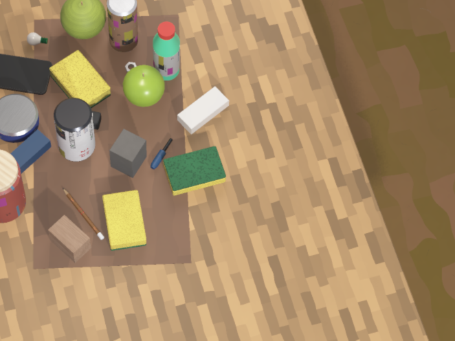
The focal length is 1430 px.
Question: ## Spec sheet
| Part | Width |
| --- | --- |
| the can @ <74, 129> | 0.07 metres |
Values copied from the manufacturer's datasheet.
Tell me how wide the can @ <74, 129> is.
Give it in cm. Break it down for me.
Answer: Real span = 7.0 cm (as stated)
So the width is 7.0 cm.
